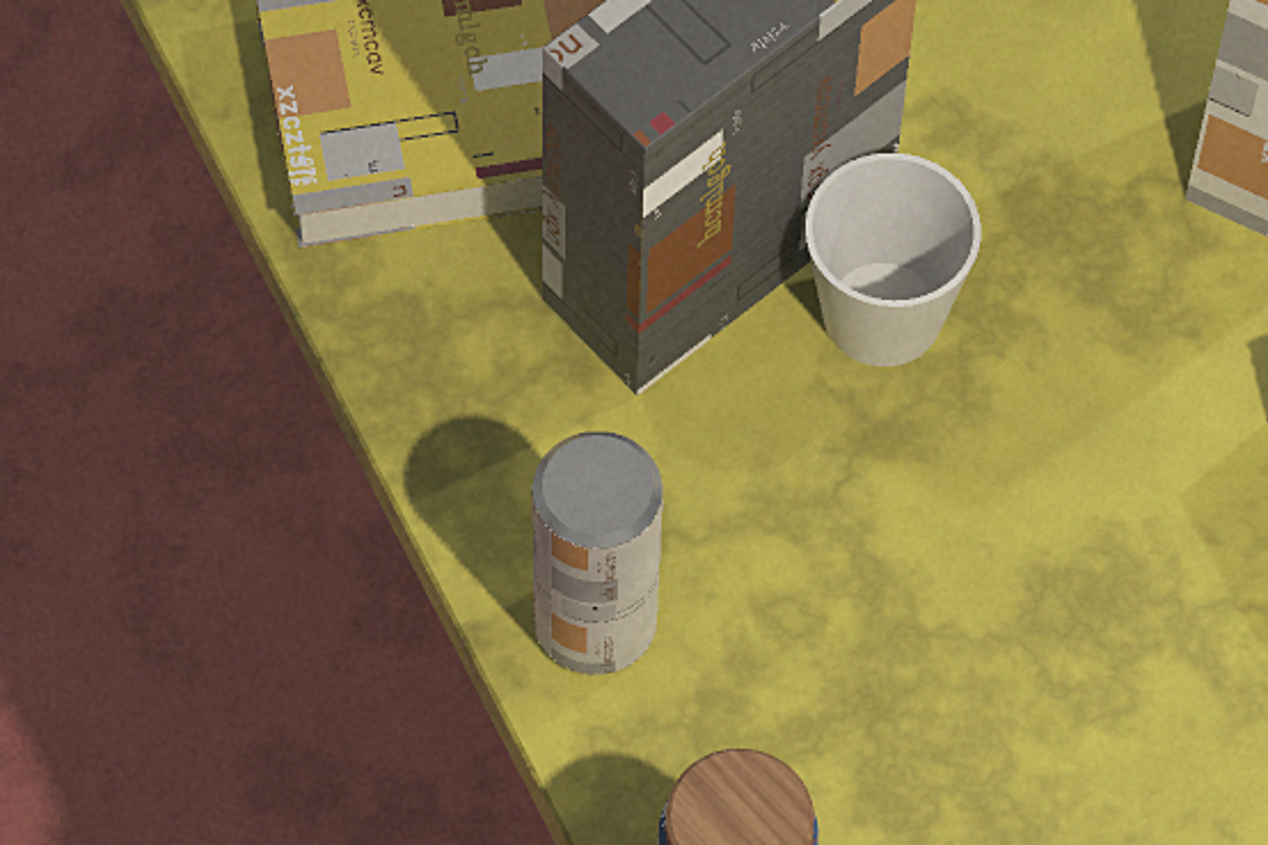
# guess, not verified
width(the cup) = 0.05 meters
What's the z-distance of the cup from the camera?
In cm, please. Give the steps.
Physical size ≈ 7.4 cm
Endpoints: (816, 273), (977, 241)
Size in the image = √((977 − 816)² + (273 − 241)²) = 164 px
Focal length ≈ 5140 px
Depth = focal length × physical size ÷ size in the image = 5140 × 7.4 ÷ 164 = 231.9 cm
